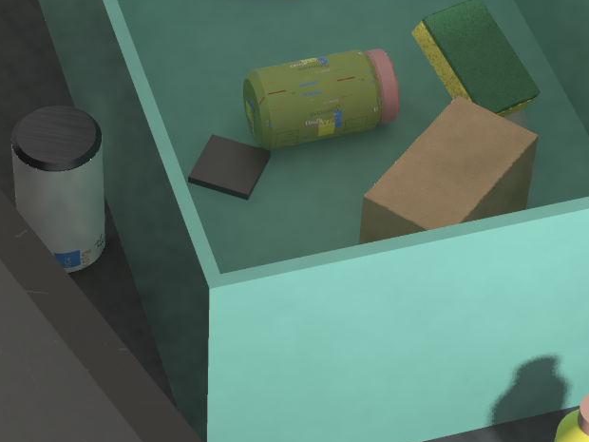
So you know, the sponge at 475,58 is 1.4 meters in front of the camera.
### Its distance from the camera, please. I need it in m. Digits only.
1.4

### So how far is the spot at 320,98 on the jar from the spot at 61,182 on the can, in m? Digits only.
0.2

